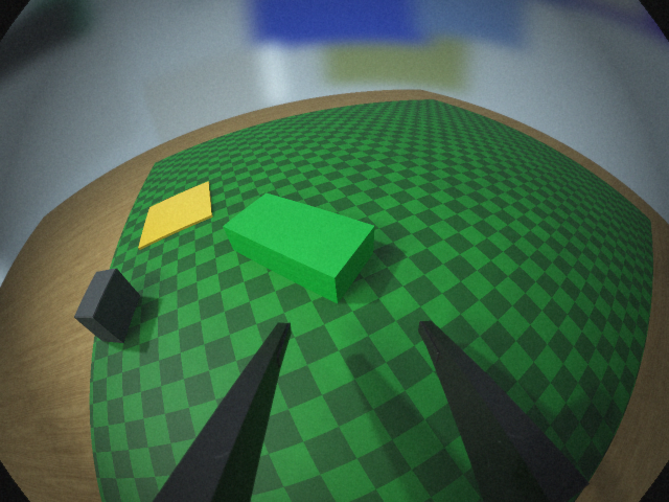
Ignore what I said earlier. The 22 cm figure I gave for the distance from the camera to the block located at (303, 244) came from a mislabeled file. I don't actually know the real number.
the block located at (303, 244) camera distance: 17 cm
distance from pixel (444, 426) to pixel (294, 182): 29 cm
